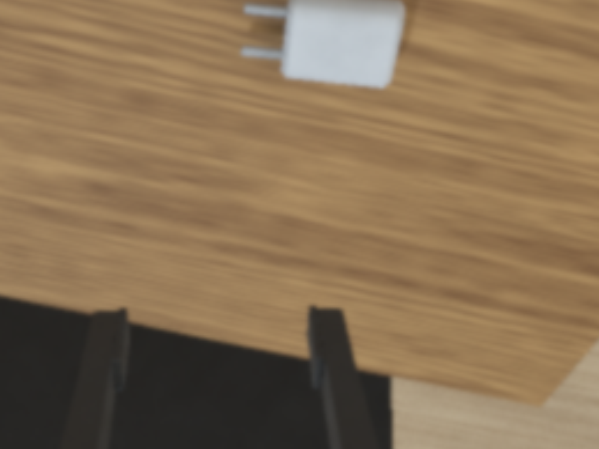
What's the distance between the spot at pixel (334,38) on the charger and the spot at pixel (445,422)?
About 163.1 cm.
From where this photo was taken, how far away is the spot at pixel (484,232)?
The depth is 40 cm.
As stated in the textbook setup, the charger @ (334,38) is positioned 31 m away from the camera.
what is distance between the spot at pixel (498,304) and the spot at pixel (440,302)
Approximately 2.9 cm.
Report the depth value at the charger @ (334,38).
31 m can't be right. It looks like about 31 cm.
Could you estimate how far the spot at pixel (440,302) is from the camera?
Roughly 43.8 cm from the viewpoint.
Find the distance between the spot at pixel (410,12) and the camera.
I'd say 31.9 cm.
